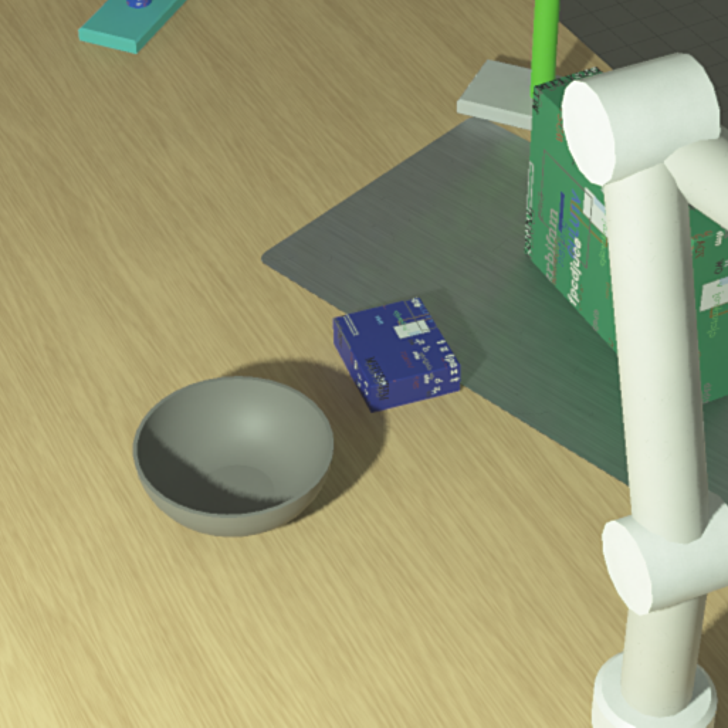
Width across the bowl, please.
0.14 meters.
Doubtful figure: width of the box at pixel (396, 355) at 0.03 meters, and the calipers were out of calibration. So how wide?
0.07 meters.
